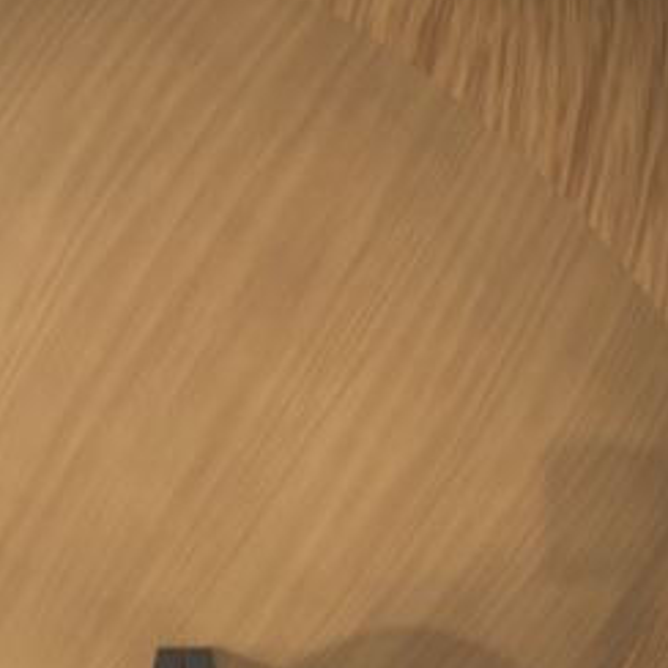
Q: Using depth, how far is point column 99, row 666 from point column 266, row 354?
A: 9.1 cm
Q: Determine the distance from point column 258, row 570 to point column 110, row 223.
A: 8.9 cm
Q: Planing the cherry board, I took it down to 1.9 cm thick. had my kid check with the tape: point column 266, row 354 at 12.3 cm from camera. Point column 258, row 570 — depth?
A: 12.4 cm
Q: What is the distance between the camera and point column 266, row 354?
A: 12.3 cm
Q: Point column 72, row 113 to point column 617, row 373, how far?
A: 16.1 cm
